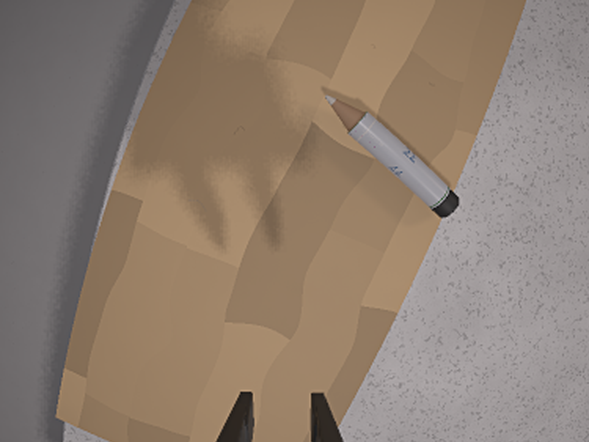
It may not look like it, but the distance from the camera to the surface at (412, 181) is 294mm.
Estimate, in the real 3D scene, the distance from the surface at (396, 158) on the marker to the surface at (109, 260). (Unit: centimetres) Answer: 22.7
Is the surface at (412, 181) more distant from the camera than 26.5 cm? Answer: yes
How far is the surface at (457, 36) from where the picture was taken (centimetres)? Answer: 30.2
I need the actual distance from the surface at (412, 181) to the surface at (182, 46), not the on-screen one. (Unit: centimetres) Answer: 19.5
